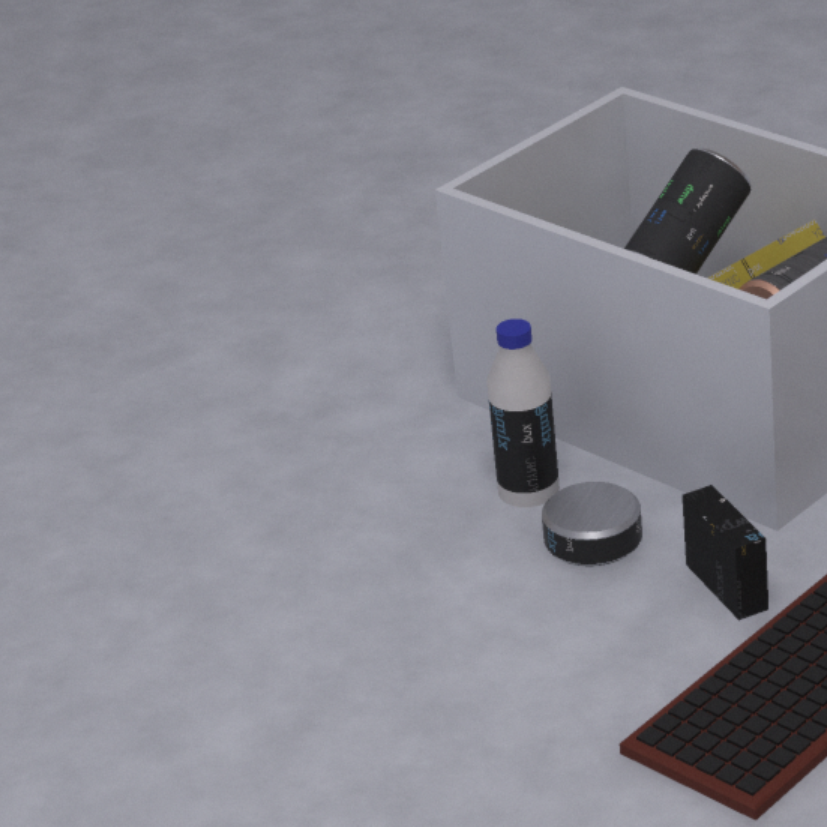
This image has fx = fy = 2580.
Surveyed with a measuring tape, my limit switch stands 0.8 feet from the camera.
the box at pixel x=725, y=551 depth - 6.9 feet
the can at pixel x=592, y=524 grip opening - 0.3 feet
